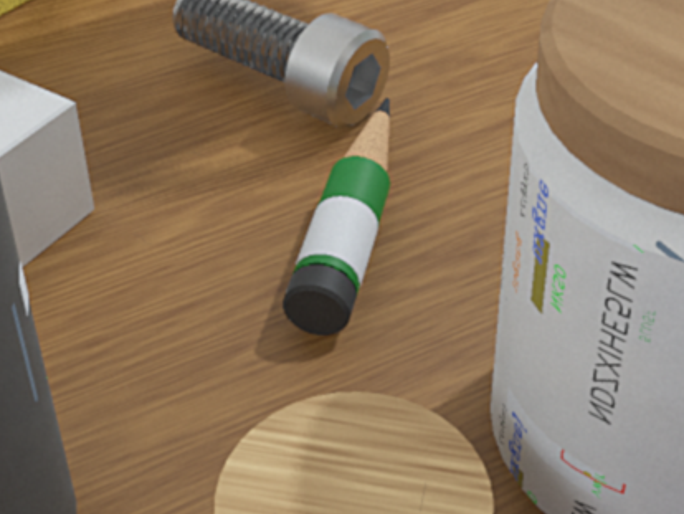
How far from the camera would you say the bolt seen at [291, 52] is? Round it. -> roughly 38 centimetres
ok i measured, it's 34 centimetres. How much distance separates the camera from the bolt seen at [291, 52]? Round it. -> 34 centimetres
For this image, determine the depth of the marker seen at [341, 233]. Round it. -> roughly 29 centimetres
